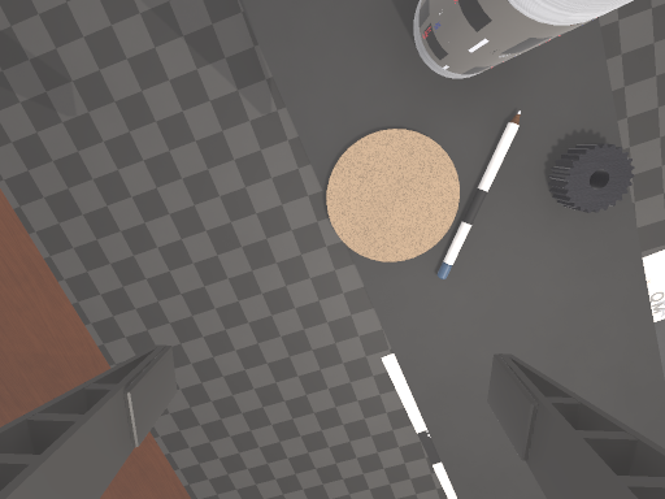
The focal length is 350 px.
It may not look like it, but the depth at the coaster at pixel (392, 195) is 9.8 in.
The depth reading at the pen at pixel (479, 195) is 9.7 in.
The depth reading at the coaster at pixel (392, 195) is 9.8 in.
